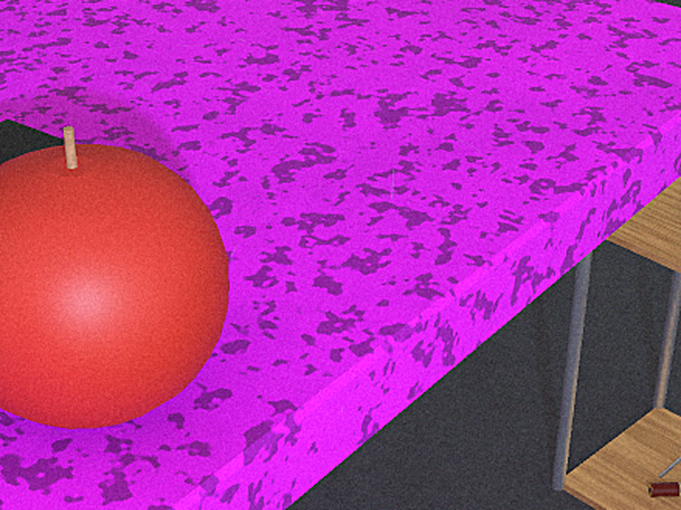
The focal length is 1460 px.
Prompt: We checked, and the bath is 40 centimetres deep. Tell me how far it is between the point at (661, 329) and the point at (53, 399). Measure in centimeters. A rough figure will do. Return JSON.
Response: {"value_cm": 143}

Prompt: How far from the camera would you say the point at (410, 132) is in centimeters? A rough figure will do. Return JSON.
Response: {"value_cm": 52}

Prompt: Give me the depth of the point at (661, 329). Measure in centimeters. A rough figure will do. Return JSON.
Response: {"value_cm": 171}

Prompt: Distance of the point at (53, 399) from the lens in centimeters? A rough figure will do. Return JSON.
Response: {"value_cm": 34}

